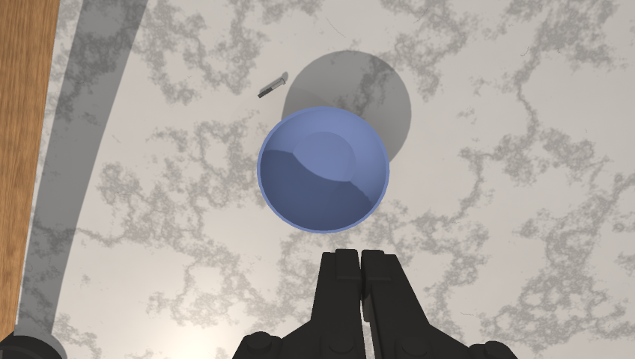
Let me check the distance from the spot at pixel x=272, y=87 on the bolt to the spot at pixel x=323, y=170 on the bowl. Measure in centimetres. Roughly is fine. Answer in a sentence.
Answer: The straight-line distance between the spot at pixel x=272, y=87 on the bolt and the spot at pixel x=323, y=170 on the bowl is 9 centimetres.
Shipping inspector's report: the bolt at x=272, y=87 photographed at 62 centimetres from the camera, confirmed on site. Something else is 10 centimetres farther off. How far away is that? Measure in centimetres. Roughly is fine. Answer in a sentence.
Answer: It works out to 72 centimetres.
